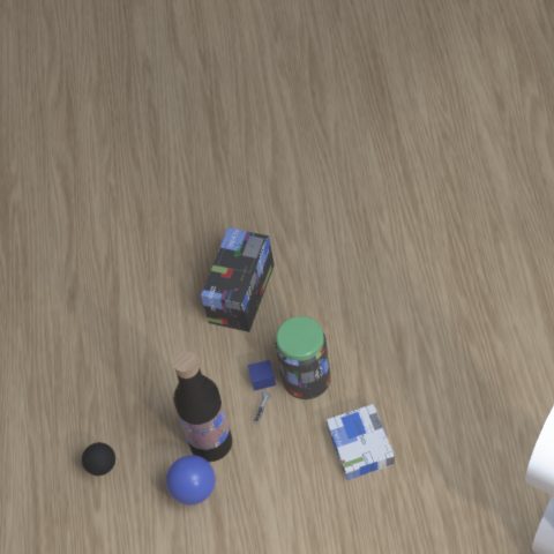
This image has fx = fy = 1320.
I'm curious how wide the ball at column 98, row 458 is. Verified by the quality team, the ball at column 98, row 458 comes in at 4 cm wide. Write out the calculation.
True span = 4.0 cm (as stated)
There's nothing to calculate: the width is 4.0 cm.
